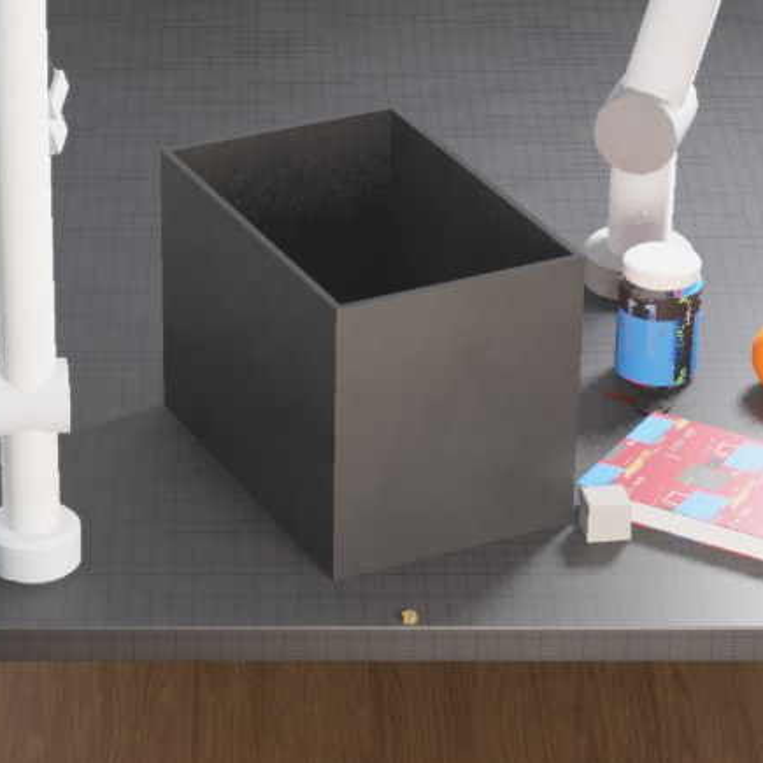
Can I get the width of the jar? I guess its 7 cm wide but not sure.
6 cm

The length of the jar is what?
12 cm

